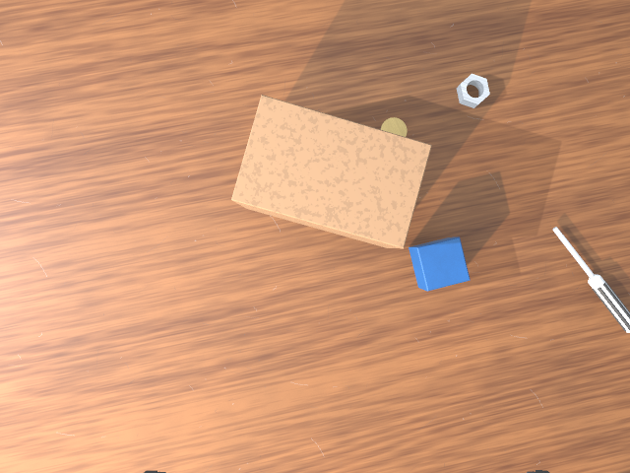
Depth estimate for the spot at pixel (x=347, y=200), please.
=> 37.7 cm
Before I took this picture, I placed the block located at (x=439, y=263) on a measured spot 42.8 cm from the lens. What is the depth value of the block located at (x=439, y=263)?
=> 42.8 cm
